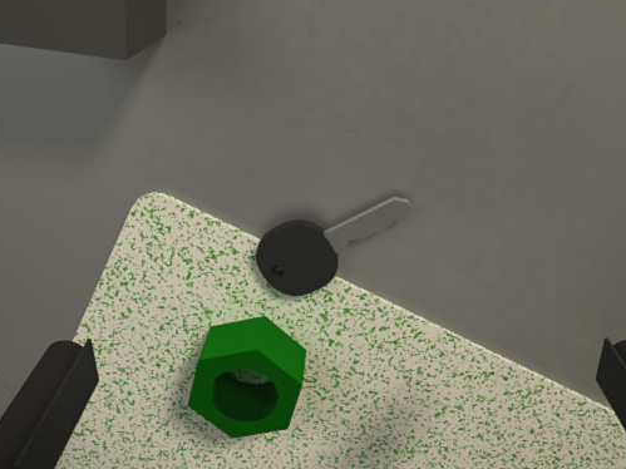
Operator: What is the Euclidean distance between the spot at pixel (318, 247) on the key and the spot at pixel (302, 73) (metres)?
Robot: About 0.05 m apart.
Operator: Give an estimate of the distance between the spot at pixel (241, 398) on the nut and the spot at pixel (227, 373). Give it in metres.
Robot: My estimate is 0.01 m.
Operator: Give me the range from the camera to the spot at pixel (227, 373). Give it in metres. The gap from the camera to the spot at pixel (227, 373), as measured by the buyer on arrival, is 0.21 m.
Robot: 0.21 m, as you mentioned.
